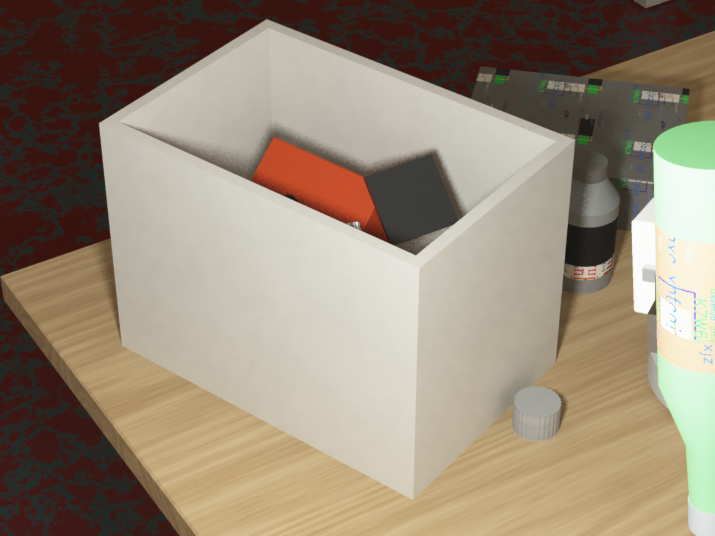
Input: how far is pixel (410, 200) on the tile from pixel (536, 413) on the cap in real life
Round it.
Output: In the real scene, pixel (536, 413) on the cap and pixel (410, 200) on the tile are separated by 0.2 meters, point to point.
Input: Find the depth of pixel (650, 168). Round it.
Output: Pixel (650, 168) is at a depth of 1.6 meters.
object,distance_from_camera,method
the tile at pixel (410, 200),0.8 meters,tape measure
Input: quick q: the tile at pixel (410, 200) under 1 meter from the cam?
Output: yep
